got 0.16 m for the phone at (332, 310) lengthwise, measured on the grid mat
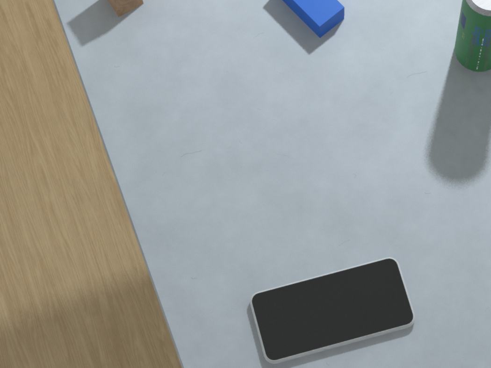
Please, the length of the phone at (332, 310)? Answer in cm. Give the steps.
Actual span = 16.0 cm (given)
There's nothing to calculate: the length is 16.0 cm.
